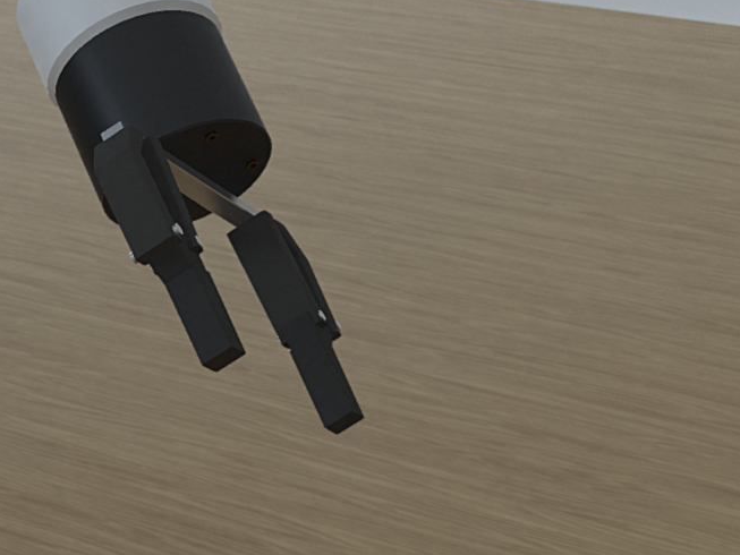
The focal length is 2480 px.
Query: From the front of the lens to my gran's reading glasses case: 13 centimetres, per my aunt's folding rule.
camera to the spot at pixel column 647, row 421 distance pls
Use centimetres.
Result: about 343.5 centimetres
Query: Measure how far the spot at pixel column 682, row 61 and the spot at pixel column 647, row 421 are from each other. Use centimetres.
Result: about 198.8 centimetres
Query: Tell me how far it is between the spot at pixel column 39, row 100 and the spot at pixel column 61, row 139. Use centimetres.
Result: about 31.4 centimetres
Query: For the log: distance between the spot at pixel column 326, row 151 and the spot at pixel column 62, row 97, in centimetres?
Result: about 376.8 centimetres
